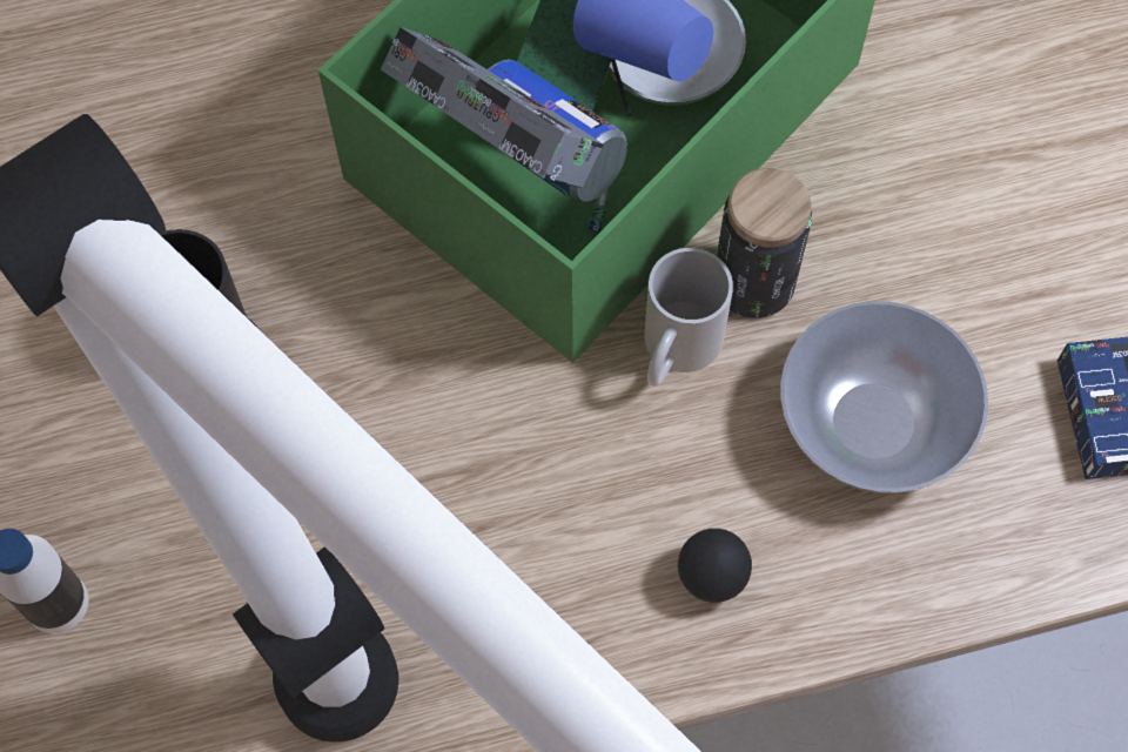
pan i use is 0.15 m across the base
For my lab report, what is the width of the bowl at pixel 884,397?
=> 0.16 m
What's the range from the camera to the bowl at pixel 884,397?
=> 1.48 m
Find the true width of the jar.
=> 0.07 m
